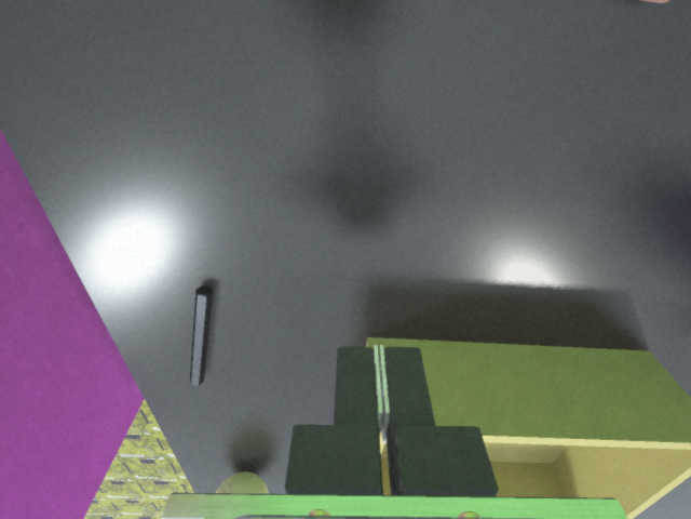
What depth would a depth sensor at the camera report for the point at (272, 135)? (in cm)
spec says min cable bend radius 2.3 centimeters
about 13.6 centimeters
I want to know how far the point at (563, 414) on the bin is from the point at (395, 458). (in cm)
about 11.9 centimeters
